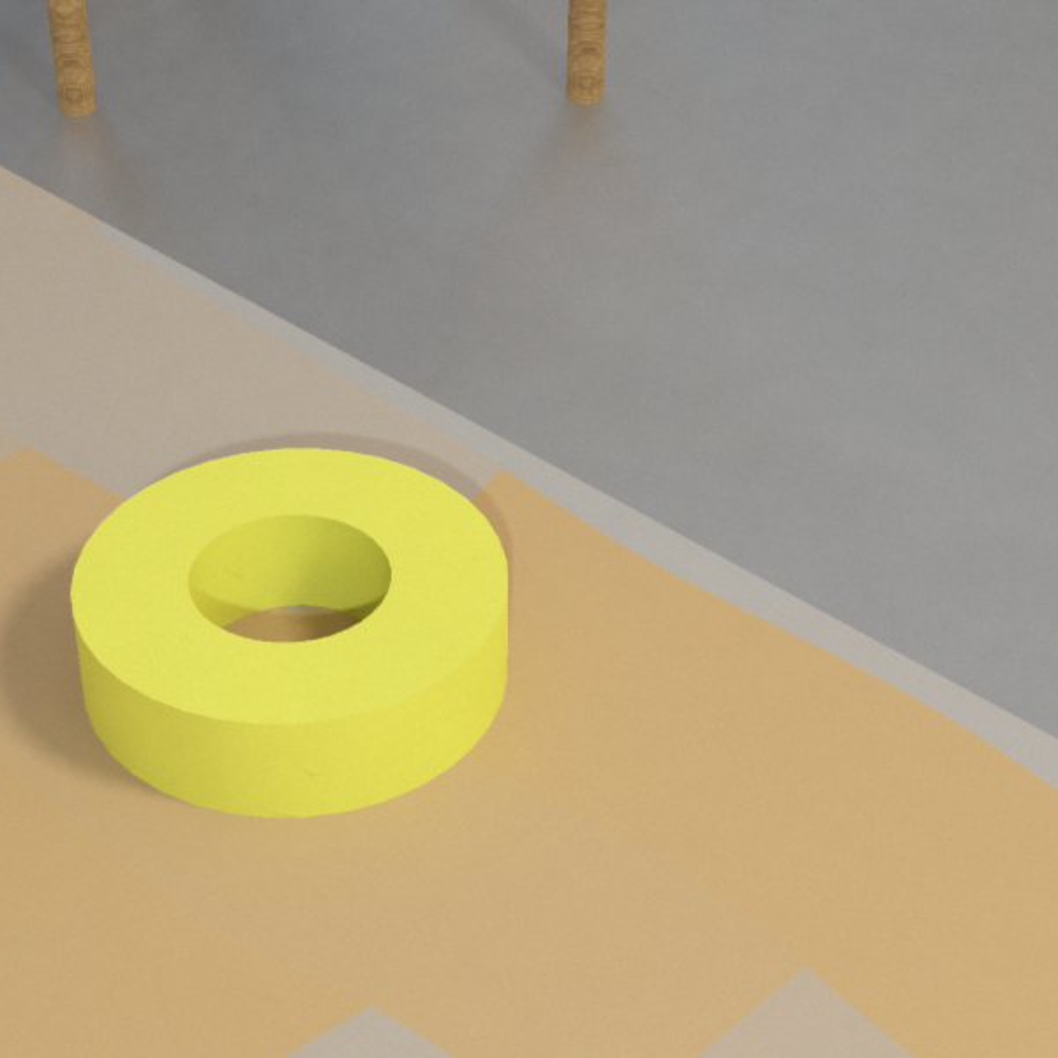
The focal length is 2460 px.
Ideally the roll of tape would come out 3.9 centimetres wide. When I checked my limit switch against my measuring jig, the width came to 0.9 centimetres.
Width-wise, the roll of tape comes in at 6.5 centimetres.
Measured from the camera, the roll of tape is 36.3 centimetres away.
